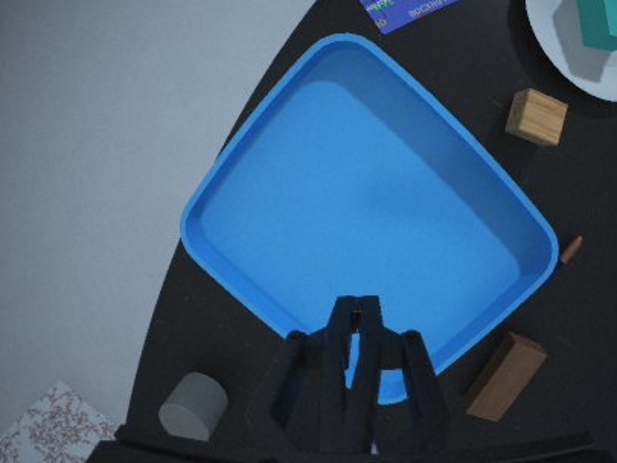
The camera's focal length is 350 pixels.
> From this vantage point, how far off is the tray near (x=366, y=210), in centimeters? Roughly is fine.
30cm
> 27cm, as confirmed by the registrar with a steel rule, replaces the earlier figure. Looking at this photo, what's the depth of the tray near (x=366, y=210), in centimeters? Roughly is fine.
27cm
